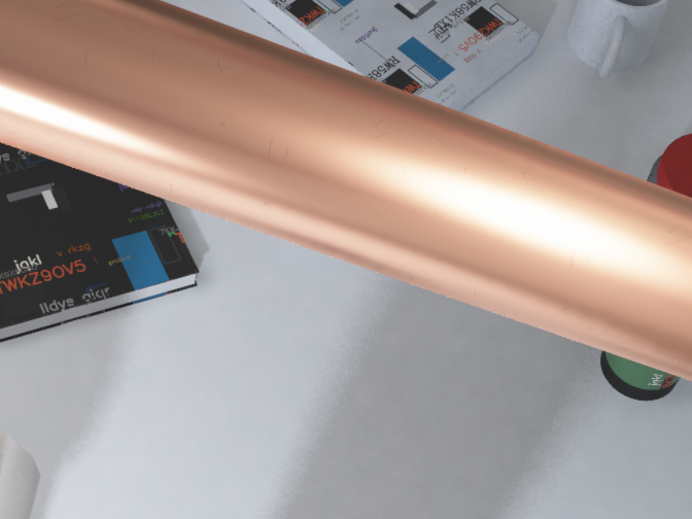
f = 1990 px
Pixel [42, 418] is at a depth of 134 cm.
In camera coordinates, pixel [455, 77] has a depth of 154 cm.
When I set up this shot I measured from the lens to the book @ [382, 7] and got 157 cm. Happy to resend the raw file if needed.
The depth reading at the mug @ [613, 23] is 155 cm.
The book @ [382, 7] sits 157 cm from the camera.
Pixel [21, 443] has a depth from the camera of 132 cm.
